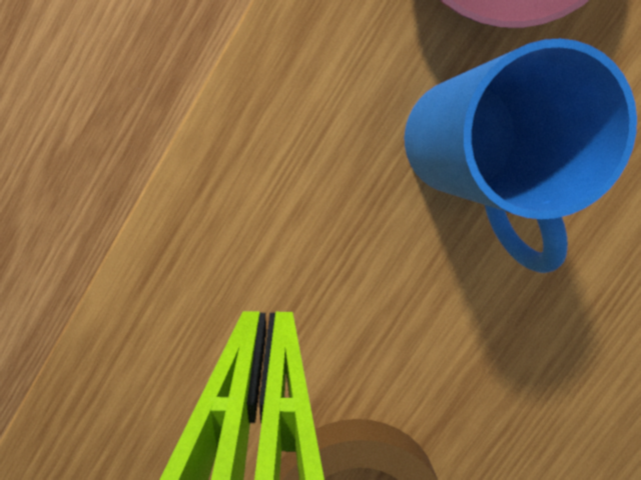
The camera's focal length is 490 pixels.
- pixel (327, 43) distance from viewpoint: 28cm
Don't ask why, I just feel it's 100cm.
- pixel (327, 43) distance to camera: 28cm
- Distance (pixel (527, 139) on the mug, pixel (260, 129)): 15cm
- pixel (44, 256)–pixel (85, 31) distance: 46cm
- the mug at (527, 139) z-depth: 27cm
